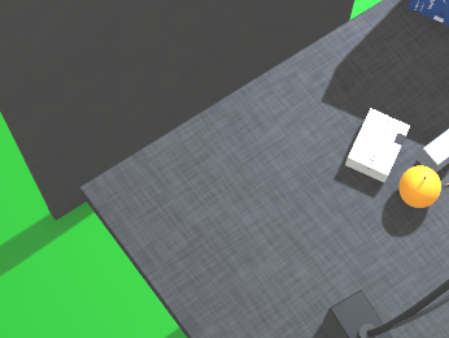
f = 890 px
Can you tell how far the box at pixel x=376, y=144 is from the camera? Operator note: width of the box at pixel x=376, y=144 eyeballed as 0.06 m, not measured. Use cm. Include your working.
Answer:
True size ~ 6.0 cm
Endpoints: (358, 136), (396, 153)
Size in the image = sqrt((396 - 358)**2 + (153 - 136)**2) = 42 px
Distance = focal length * true size / size in the image = 890 * 6.0 / 42 = 127.1 cm
